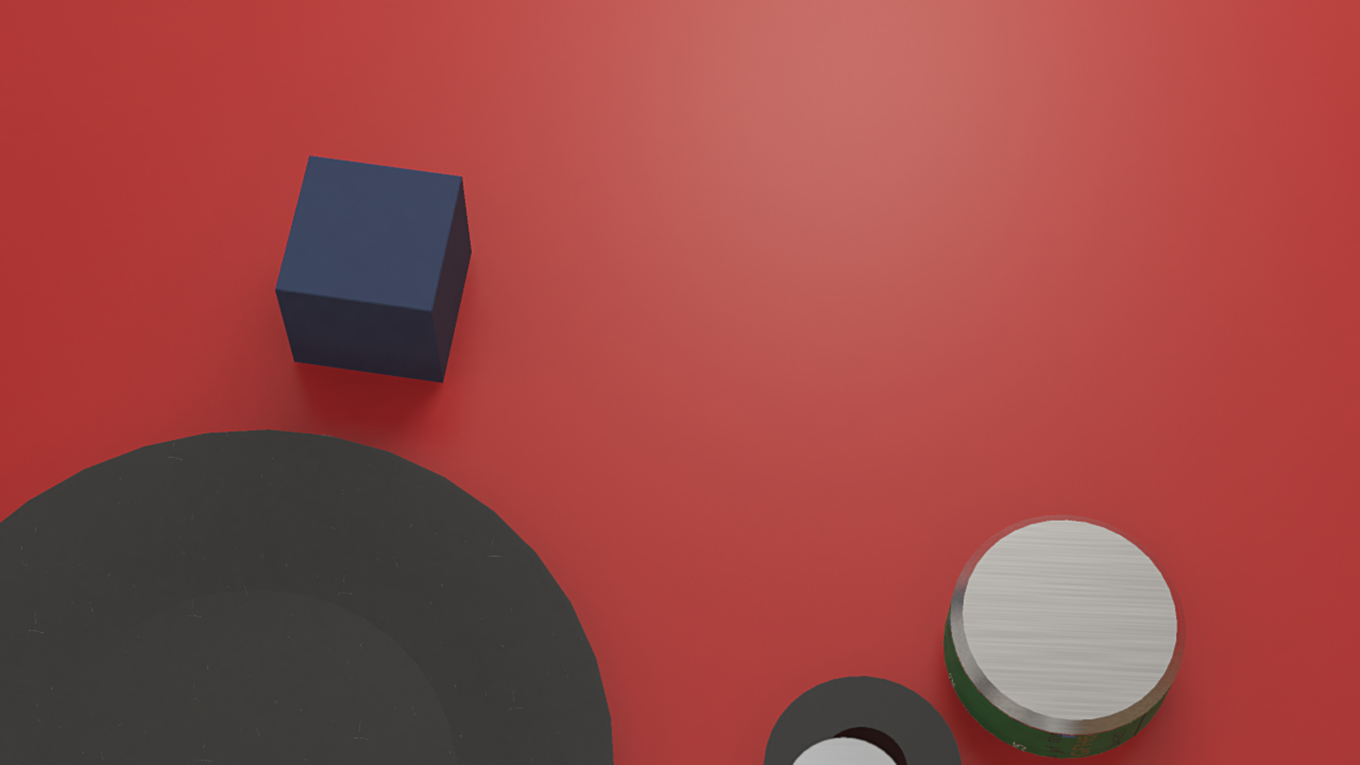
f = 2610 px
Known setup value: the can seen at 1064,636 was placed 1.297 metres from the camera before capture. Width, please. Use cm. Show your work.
Distance from the camera = 129.7 cm, as given
Endpoints: (956, 583), (1167, 689)
Span in the image = √((1167 − 956)² + (689 − 583)²) = 236 px
True span = distance from the camera × span in the image ÷ focal length = 129.7 × 236 ÷ 2610 = 11.7 cm
